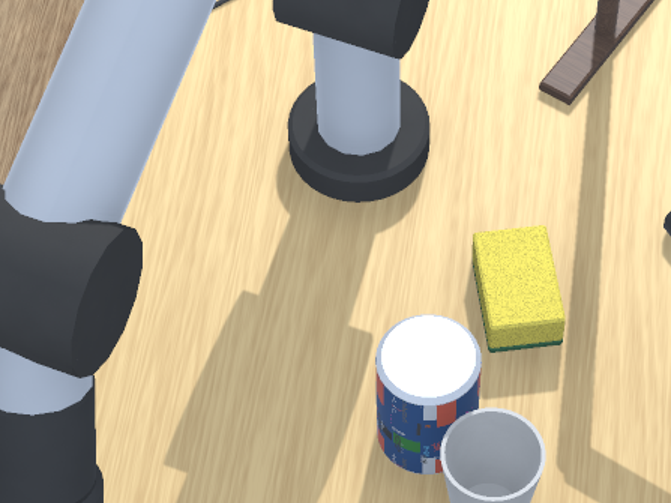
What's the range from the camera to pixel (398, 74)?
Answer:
Around 1.59 m.
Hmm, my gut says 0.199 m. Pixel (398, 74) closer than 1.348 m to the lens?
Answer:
Nope.
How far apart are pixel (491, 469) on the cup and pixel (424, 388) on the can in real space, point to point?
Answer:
Around 0.103 m.
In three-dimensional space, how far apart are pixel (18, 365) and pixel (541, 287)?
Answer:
Around 0.529 m.
